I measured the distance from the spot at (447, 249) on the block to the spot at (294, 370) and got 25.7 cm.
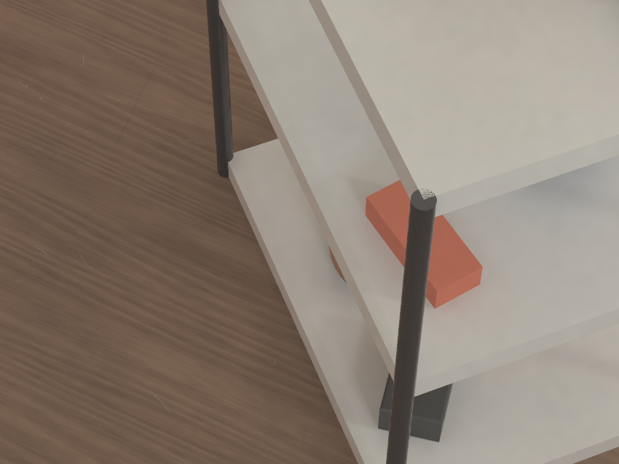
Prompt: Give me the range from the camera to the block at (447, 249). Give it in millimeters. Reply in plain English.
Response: The depth is 1087 mm.

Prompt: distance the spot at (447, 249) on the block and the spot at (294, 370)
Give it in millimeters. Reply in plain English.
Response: 257 mm

